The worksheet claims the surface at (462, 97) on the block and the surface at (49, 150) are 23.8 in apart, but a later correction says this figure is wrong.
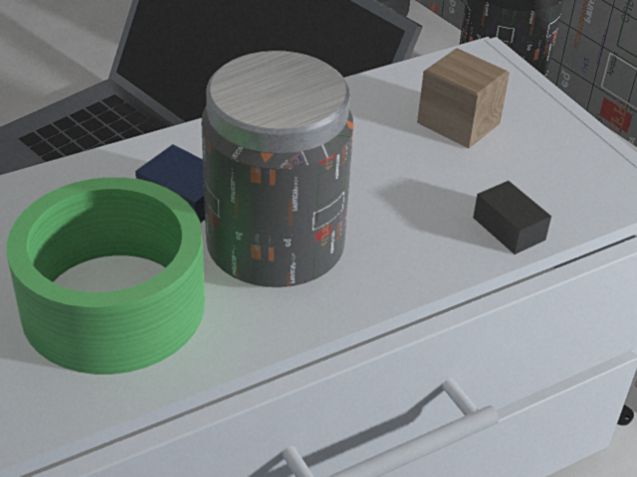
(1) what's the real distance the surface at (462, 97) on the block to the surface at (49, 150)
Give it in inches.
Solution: They're about 19.2 in apart.
